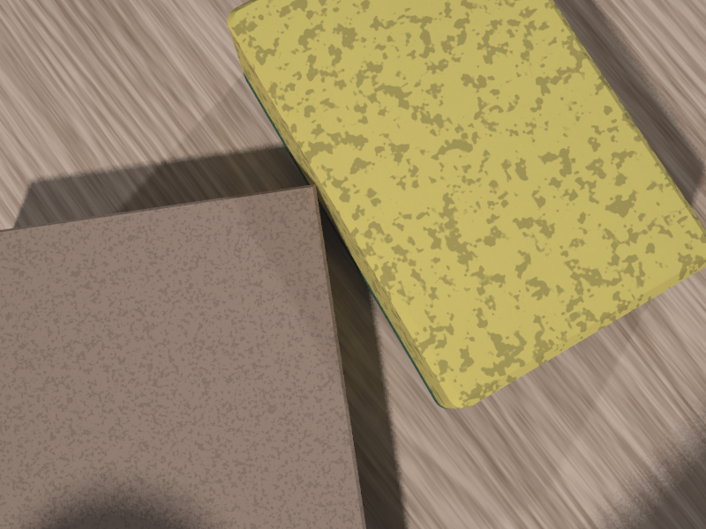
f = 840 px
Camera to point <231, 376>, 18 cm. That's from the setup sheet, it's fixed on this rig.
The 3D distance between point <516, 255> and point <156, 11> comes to 12 cm.
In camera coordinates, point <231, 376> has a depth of 18 cm.
